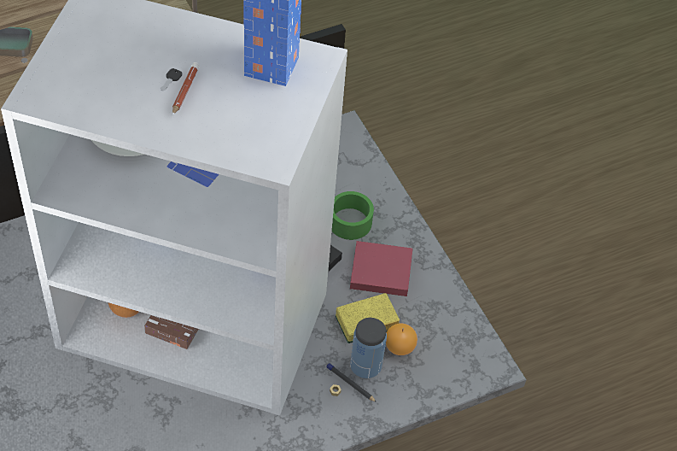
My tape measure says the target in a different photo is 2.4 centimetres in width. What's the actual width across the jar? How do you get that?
Distance ≈ 245.4 cm
Edges: (353, 346), (384, 349)
Apparent size = √((384 - 353)² + (349 - 346)²) = 31 px
Focal length ≈ 1290 px
True size = distance × apparent size / focal length = 245.4 × 31 / 1290 = 5.9 cm
